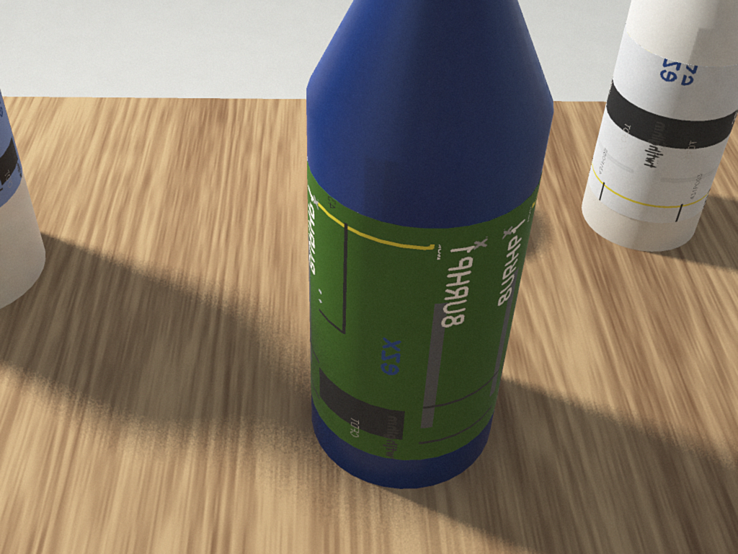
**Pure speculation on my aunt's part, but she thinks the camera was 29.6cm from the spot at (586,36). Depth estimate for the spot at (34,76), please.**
about 190.7cm

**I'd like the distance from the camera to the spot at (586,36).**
about 212.1cm

